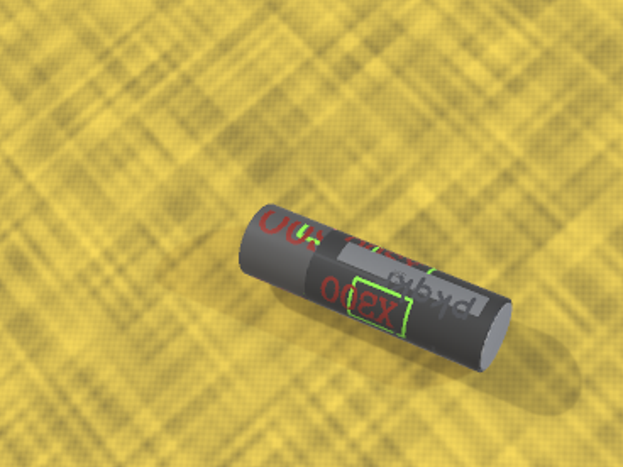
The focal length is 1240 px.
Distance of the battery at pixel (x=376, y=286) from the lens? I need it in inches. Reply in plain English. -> It's 8.6 inches away.
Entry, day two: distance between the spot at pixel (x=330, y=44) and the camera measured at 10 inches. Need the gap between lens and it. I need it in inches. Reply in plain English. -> The depth is 10 inches.
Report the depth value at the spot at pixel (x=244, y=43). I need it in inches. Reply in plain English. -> Depth: 10.2 inches.
